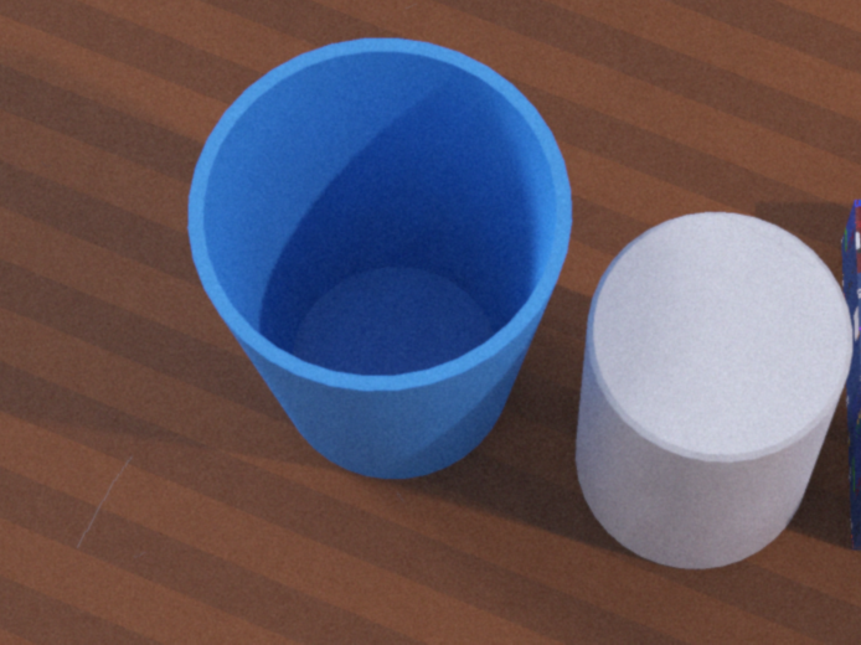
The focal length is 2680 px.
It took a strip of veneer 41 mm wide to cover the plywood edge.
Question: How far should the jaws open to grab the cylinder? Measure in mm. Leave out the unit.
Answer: 52

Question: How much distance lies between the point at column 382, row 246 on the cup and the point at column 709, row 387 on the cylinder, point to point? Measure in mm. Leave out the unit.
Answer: 114

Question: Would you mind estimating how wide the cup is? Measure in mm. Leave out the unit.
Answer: 76

